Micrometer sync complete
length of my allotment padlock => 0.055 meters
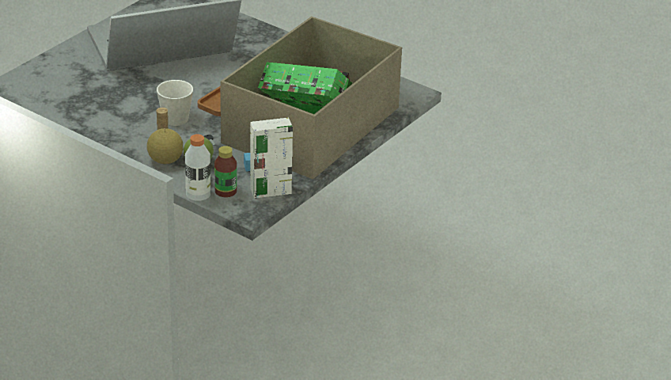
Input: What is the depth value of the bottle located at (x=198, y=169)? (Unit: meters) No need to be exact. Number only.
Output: 3.7
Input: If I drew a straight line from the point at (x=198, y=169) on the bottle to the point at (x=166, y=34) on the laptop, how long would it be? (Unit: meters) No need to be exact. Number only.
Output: 0.6
